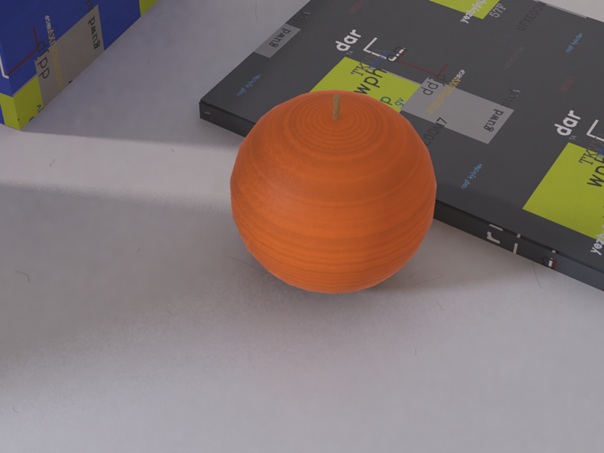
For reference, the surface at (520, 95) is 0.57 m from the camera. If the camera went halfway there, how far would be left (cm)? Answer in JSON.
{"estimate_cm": 28.5}

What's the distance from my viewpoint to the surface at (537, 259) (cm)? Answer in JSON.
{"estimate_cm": 50.1}

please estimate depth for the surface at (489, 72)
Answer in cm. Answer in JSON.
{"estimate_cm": 58.3}

